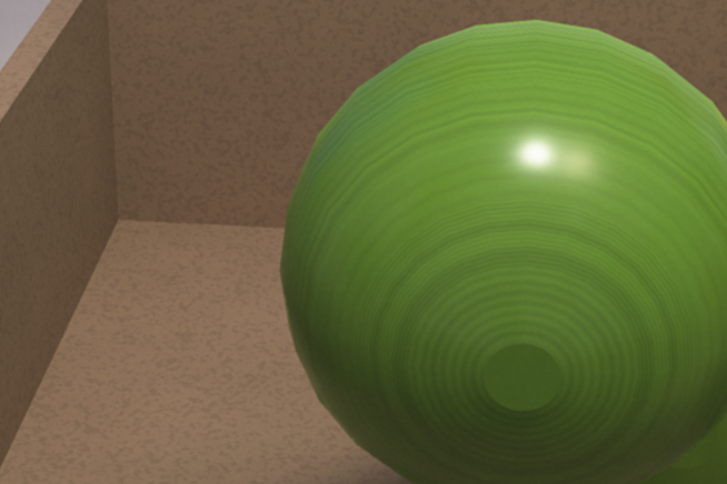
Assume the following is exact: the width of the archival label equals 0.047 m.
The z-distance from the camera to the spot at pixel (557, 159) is 0.277 m.
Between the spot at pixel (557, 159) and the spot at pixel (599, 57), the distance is 0.023 m.
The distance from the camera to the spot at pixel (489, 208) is 0.276 m.
